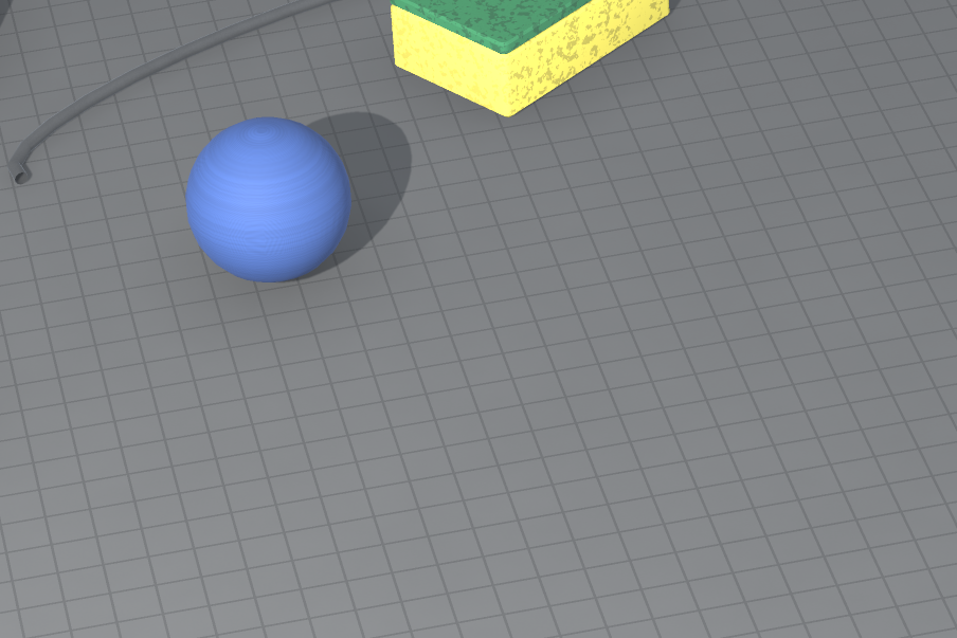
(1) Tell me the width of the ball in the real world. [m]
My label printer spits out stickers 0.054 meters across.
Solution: 0.07 meters
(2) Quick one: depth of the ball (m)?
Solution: 1.78 meters
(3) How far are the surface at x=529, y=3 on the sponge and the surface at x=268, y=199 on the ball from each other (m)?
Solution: 0.19 meters
